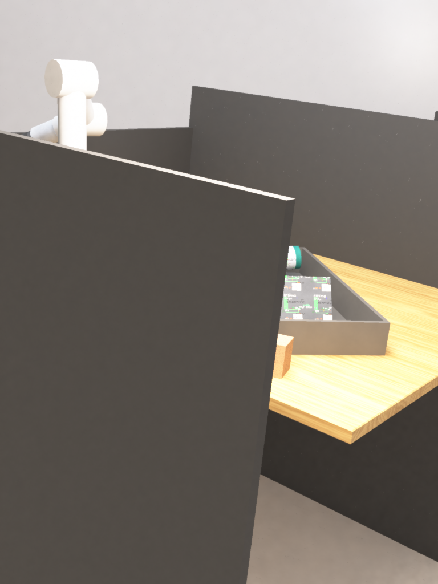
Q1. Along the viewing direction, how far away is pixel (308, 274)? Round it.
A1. around 83 inches

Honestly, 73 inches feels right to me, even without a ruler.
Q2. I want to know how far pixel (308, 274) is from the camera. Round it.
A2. around 83 inches

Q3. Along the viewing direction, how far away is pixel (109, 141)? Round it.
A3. around 93 inches

